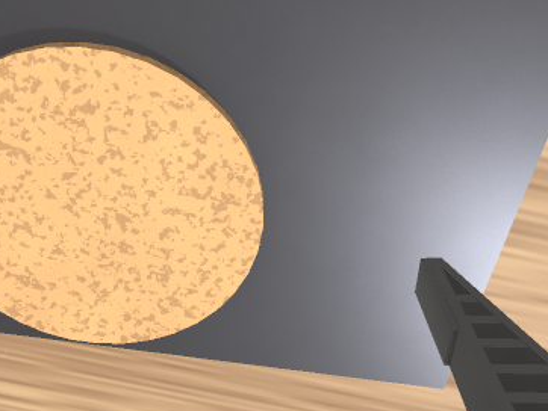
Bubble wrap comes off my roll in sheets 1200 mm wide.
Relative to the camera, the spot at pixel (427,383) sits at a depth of 220 mm.
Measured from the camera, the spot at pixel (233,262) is 187 mm away.
